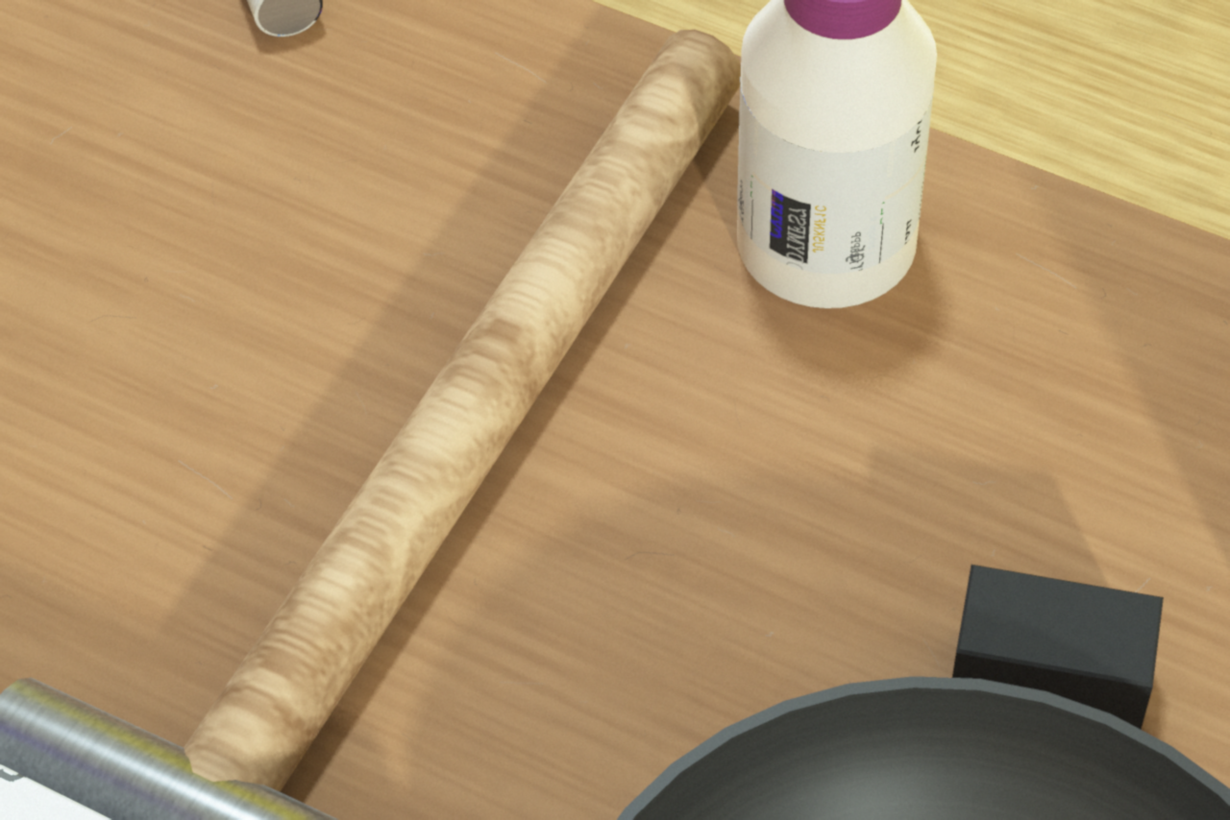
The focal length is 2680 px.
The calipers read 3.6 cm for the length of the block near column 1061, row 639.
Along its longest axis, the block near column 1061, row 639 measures 3.6 cm.
